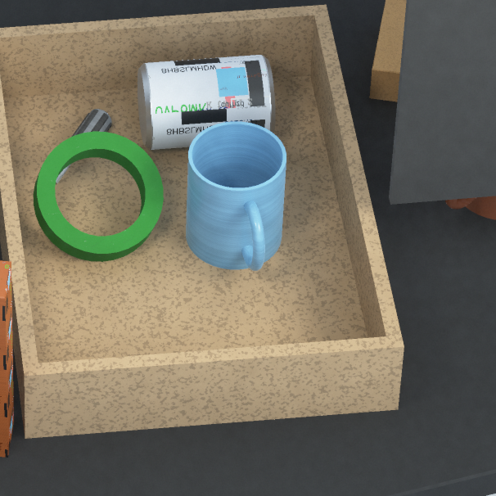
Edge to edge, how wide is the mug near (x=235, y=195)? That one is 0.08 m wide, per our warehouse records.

The width of the mug near (x=235, y=195) is 0.08 m.

